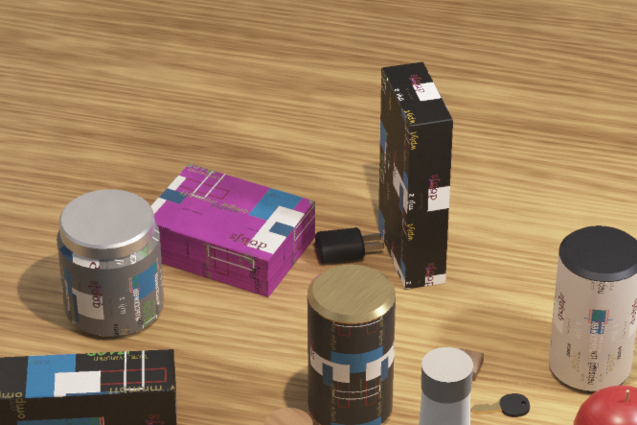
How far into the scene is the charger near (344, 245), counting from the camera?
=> about 5.6 feet
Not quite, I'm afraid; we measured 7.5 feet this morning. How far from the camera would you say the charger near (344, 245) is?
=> 7.5 feet
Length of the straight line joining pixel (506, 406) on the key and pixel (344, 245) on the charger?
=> about 1 foot
